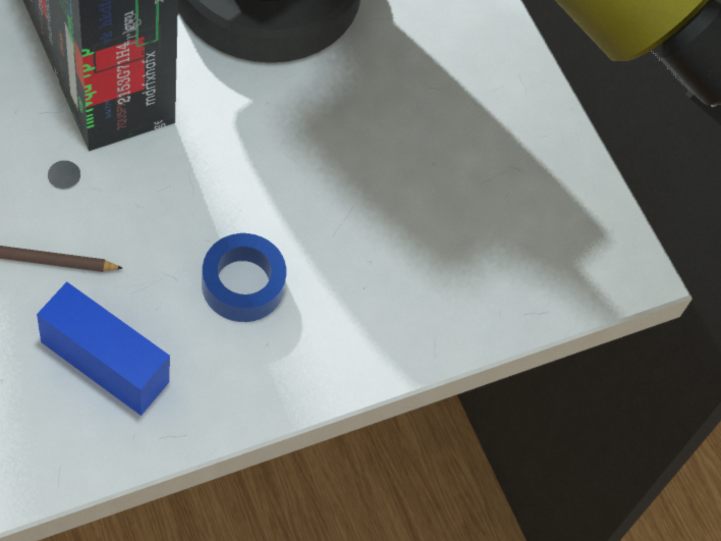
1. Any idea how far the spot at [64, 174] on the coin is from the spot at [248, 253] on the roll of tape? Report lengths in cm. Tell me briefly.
Estimated: 12.8 centimeters.
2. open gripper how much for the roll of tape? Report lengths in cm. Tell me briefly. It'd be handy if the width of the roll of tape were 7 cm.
Maybe 5 centimeters.
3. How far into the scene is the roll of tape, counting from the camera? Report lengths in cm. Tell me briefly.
Depth: 93.9 centimeters.
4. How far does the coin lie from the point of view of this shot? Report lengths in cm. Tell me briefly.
Depth: 96.9 centimeters.
